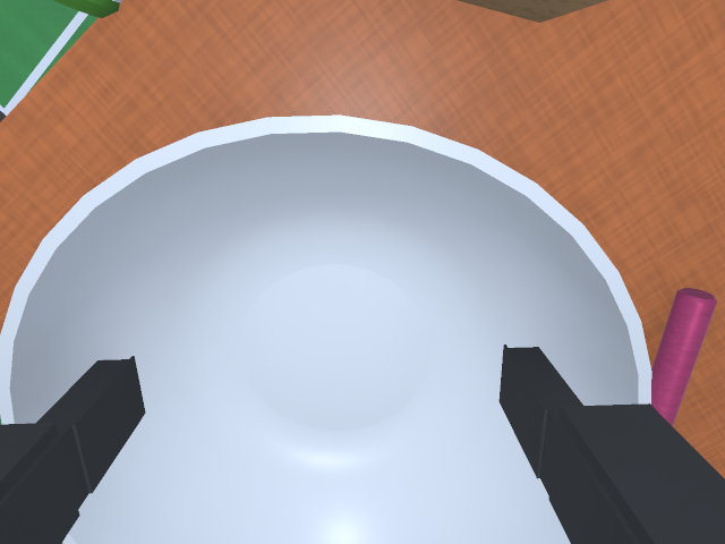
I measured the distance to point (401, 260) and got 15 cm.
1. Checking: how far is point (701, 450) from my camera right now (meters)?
About 0.183 meters.
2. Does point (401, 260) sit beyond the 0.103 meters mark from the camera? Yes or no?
Yes.
